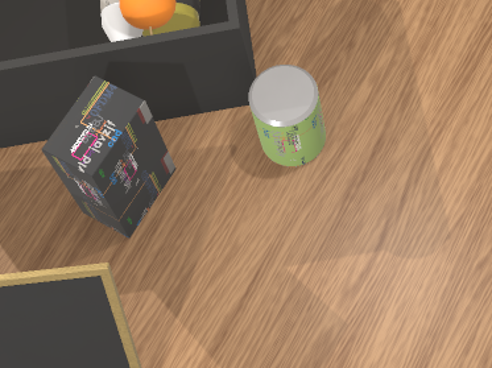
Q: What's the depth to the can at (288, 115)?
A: It's roughly 1.28 m from the lens.
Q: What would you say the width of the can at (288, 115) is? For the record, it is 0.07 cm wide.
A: Roughly 0.07 m. The 0.07 cm figure must have the wrong number or unit.
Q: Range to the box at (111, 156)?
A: I'd estimate 1.23 m.
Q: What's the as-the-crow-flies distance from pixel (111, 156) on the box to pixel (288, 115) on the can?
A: Straight line: 0.19 m.
